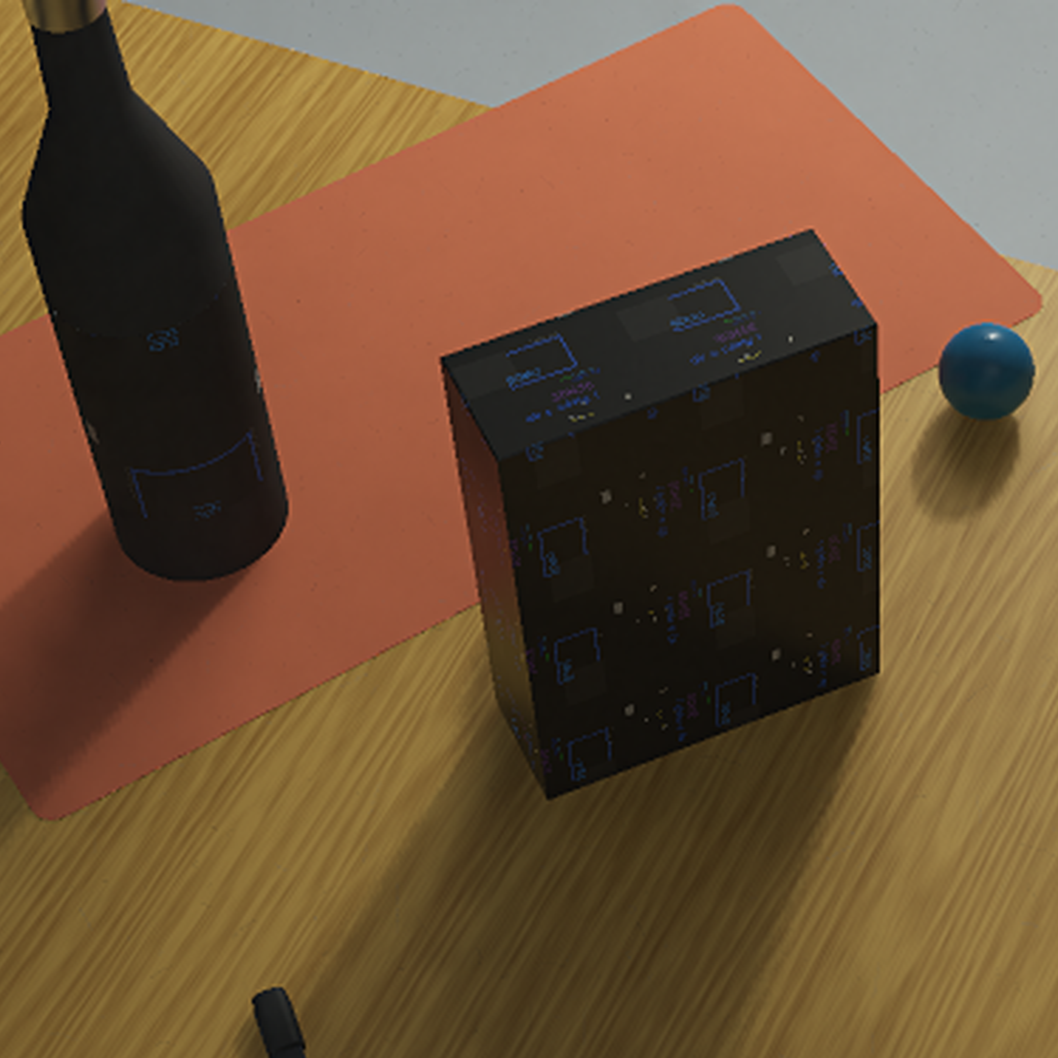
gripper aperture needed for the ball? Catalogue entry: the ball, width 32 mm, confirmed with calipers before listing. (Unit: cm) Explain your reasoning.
Physical size = 3.2 cm (as stated)
So the width is 3.2 cm.
